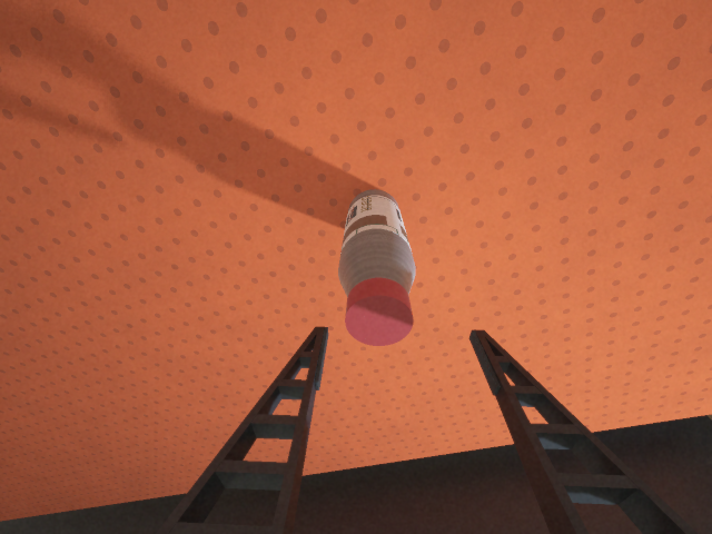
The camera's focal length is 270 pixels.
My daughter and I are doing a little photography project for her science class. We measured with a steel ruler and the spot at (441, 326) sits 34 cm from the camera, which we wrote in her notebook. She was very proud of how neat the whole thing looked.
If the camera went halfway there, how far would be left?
17 cm

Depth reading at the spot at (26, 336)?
37.8 cm

